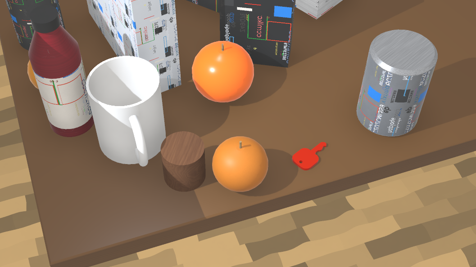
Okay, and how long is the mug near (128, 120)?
12.6 cm.

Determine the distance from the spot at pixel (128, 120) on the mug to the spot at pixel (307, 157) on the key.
21.5 cm.

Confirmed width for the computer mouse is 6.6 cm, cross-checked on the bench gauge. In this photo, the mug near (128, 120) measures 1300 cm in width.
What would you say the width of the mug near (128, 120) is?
I think there's been a mix-up: it looks like 7.8 cm, not 1300 cm.

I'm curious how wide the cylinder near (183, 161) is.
4.7 cm.

